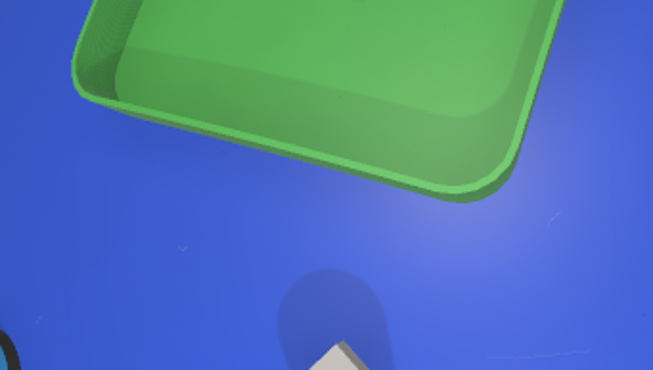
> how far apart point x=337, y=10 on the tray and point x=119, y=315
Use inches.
9.8 inches
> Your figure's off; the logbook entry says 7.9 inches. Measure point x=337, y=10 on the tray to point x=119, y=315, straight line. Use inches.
7.9 inches
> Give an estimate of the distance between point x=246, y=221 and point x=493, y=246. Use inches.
4.9 inches
